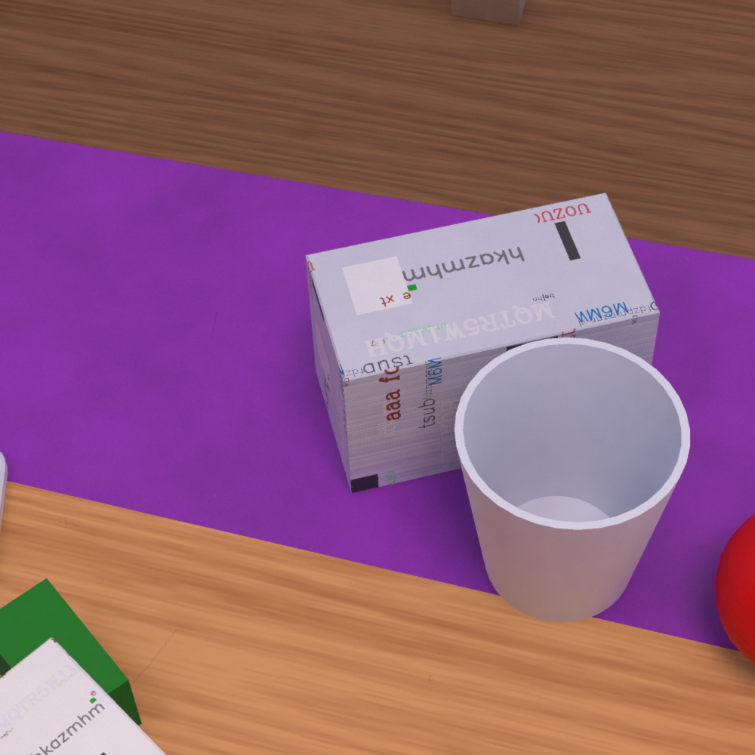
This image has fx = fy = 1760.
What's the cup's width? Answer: 7.9 centimetres
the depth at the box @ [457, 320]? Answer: 67.2 centimetres
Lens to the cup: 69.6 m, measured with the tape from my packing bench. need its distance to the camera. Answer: It looks closer to 69.6 centimetres, so I'd double-check that 69.6 m.
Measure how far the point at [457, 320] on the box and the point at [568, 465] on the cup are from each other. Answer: 7.6 centimetres
